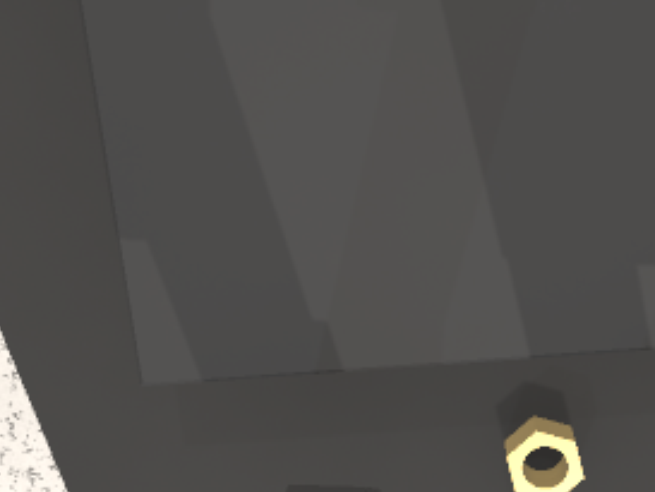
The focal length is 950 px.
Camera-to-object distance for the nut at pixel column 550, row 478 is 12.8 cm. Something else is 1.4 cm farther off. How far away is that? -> 14.2 cm
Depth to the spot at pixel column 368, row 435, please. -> 13.3 cm
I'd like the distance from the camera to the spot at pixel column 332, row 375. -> 13.1 cm
